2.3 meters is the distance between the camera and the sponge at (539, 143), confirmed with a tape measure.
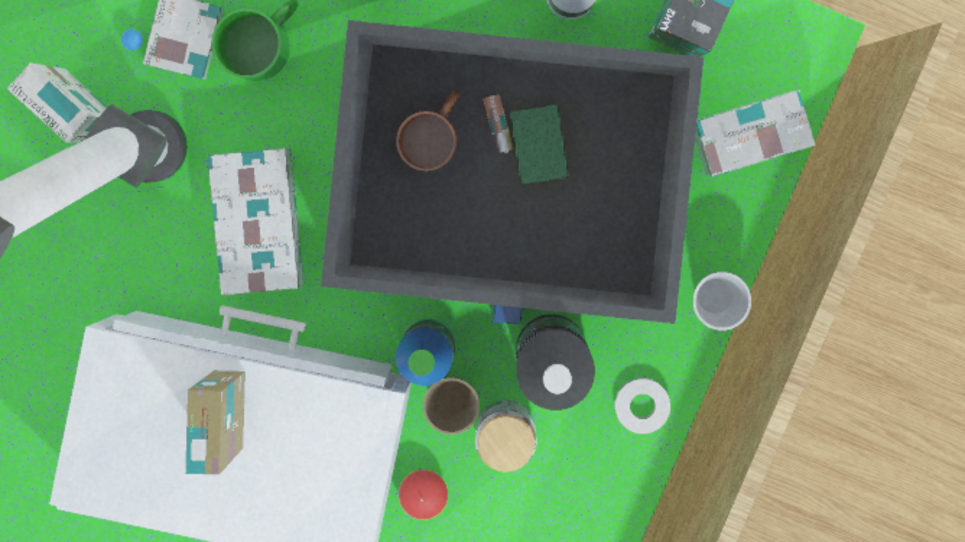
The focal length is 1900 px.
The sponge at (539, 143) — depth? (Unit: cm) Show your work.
Distance from the camera ≈ 230.0 cm (given)
Answer: 230.0 cm
